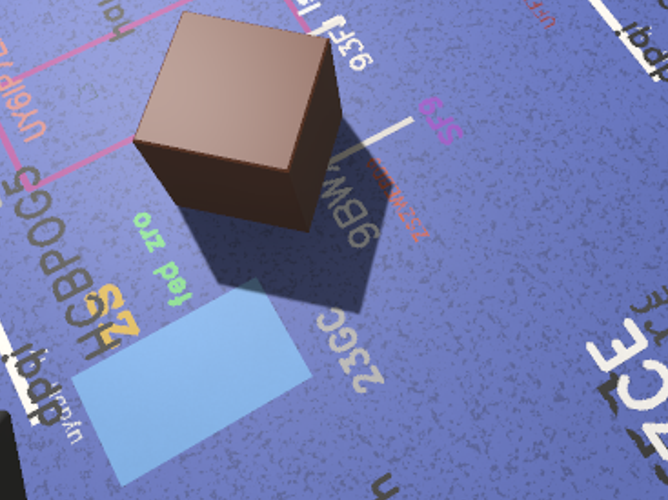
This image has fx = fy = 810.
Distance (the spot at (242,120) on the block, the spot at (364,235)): 1.7 inches
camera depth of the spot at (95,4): 8.9 inches
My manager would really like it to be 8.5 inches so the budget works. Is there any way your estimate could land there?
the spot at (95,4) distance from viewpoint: 8.9 inches
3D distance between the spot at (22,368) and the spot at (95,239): 1.3 inches
